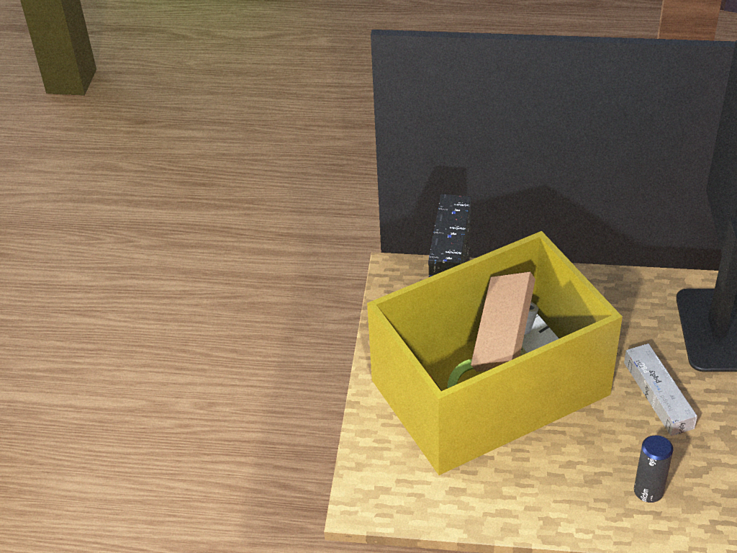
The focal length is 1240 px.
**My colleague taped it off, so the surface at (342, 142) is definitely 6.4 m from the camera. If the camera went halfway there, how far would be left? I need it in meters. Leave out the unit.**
3.2

